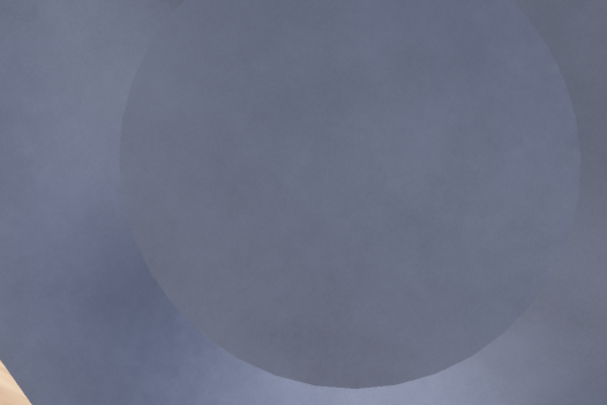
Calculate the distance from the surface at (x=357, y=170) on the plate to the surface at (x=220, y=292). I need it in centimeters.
5.9
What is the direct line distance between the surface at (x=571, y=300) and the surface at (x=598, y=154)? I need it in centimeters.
4.8
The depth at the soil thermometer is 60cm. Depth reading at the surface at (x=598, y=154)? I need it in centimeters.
48.4
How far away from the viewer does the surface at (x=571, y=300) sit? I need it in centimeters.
47.4
